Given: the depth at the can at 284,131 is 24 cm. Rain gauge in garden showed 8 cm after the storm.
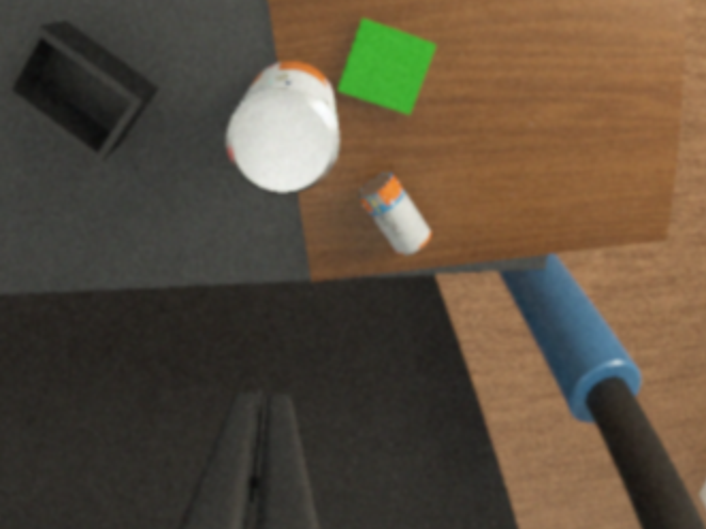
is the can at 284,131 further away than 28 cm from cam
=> no
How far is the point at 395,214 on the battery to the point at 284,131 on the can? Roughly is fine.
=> 11 cm
